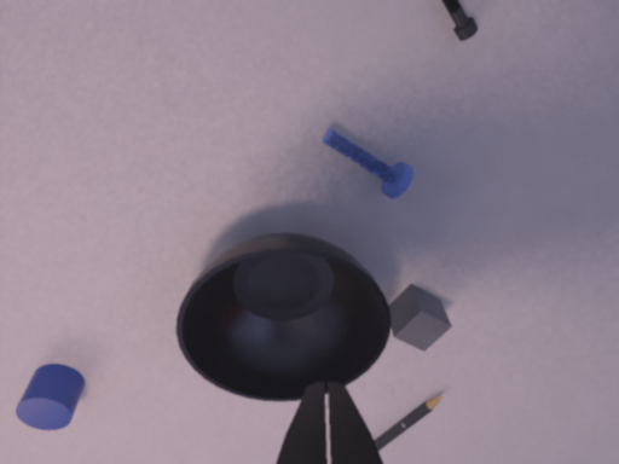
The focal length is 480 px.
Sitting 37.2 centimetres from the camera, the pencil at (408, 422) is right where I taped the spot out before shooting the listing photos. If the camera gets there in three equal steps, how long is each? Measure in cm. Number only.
12.4
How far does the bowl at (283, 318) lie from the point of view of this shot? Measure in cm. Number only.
30.5
